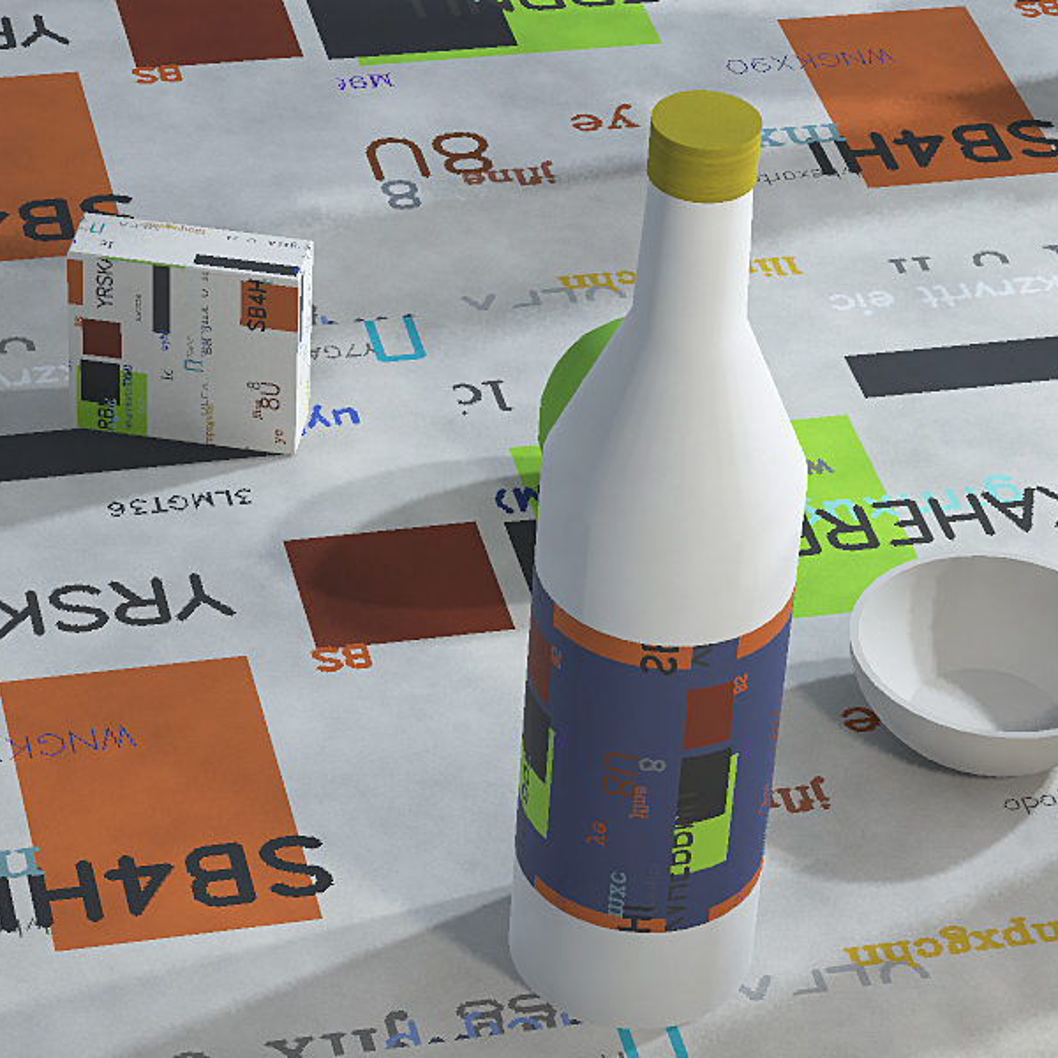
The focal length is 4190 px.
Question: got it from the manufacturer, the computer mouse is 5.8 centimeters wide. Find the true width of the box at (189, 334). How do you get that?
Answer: Depth ≈ 147.1 cm
Edge pixels: (70, 319), (310, 348)
Span in pixels = √((310 - 70)² + (348 - 319)²) = 242 px
Physical span = depth × span in pixels / focal length = 147.1 × 242 / 4190 = 8.5 cm
